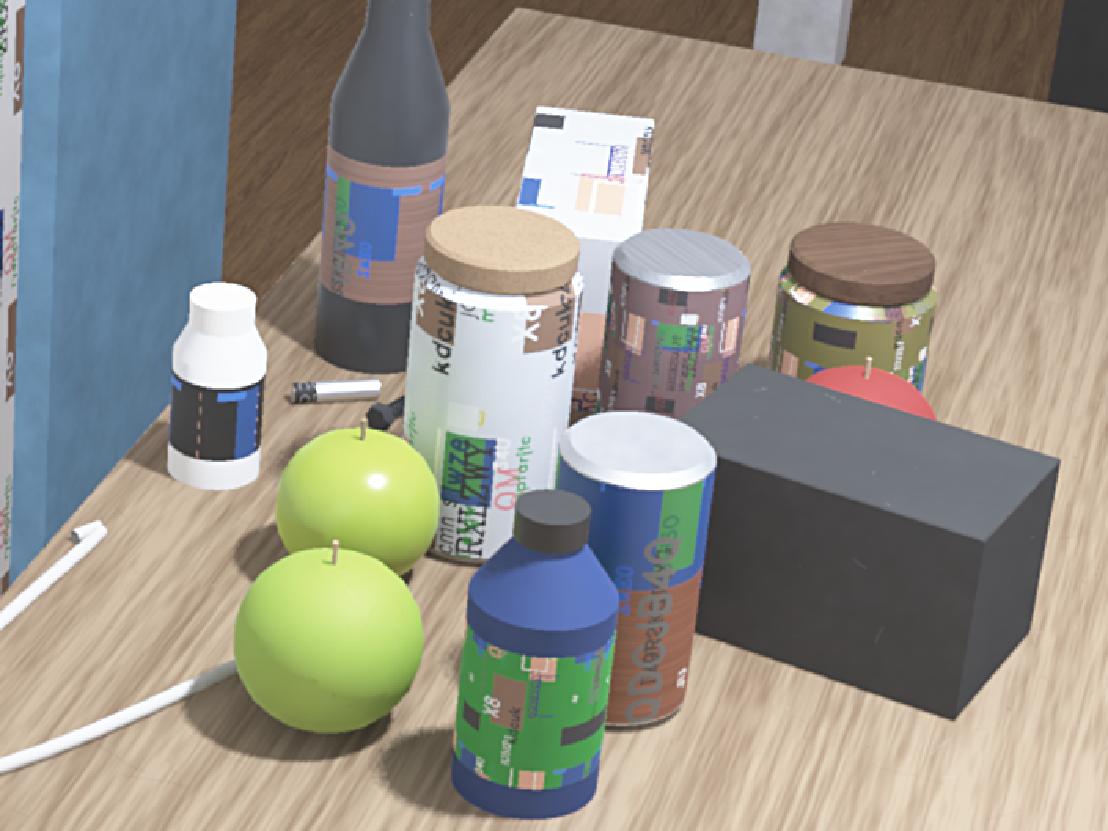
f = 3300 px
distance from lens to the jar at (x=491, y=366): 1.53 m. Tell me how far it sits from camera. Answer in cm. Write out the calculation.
Depth ≈ 153.0 cm (from the question)
Answer: 153.0 cm
